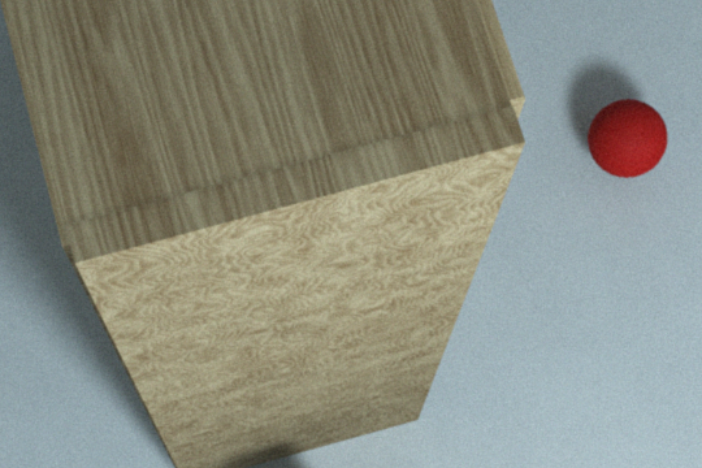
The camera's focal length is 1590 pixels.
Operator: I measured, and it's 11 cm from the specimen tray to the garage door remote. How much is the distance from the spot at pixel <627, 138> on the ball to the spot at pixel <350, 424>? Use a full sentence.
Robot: From the spot at pixel <627, 138> on the ball to the spot at pixel <350, 424> it is 33.6 cm.
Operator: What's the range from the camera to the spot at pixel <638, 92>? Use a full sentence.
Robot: The z-distance from the camera to the spot at pixel <638, 92> is 141.6 cm.
